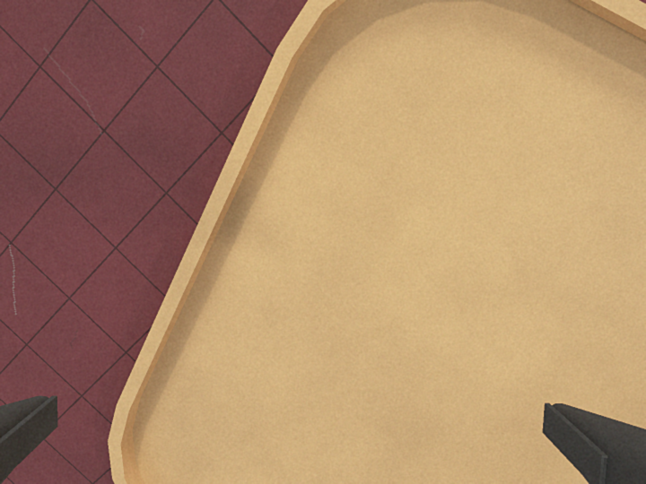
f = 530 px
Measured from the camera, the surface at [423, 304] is 0.2 m away.
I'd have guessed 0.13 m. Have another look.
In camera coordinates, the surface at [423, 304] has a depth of 0.2 m.
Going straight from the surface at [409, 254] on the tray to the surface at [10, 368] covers 0.19 m.
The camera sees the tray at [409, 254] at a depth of 0.19 m.
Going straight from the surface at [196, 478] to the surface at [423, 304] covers 0.13 m.
